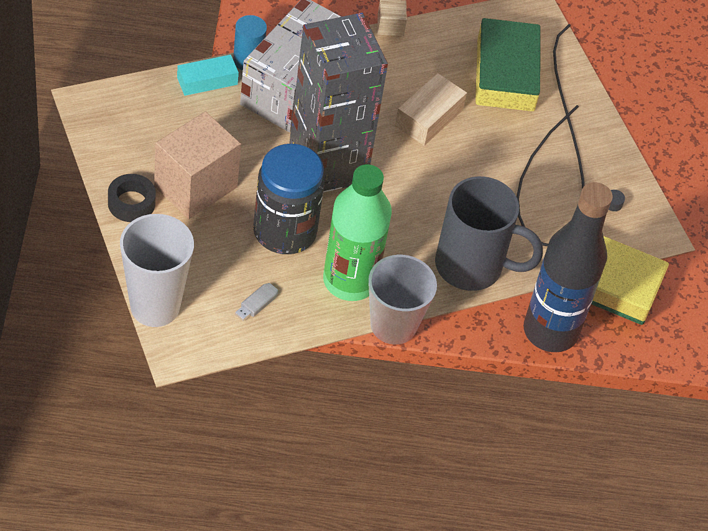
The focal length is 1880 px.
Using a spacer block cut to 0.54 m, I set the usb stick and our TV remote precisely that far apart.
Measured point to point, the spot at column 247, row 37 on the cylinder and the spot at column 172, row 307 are 0.36 m apart.
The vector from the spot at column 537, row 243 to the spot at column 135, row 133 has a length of 0.47 m.
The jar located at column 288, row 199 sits 1.92 m from the camera.
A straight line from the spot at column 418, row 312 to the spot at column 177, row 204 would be 0.3 m long.
